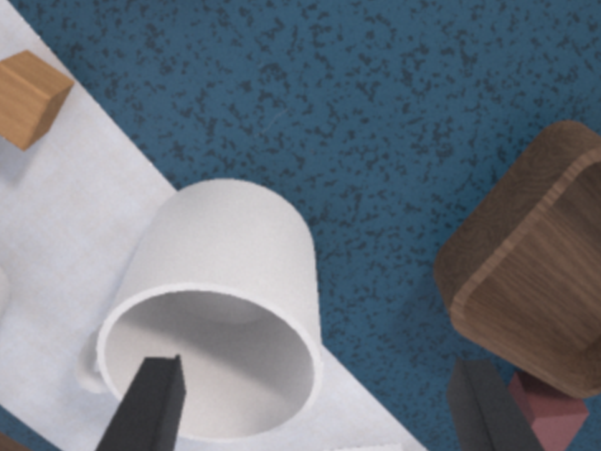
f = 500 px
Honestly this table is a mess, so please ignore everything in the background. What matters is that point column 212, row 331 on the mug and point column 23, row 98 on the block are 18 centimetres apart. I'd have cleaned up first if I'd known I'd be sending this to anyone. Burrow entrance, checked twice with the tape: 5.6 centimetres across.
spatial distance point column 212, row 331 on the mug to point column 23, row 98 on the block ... 18 centimetres
